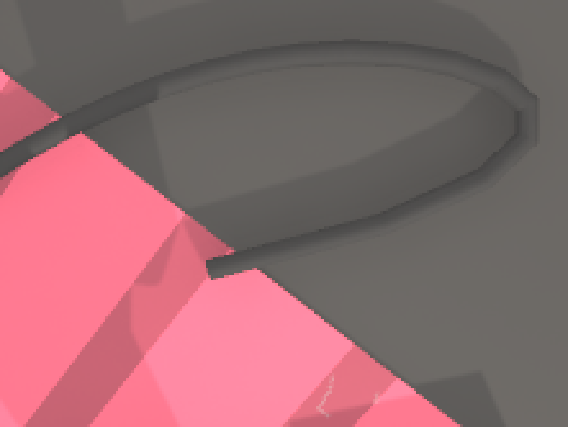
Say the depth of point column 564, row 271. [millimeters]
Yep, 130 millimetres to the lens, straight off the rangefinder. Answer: 130 millimetres.
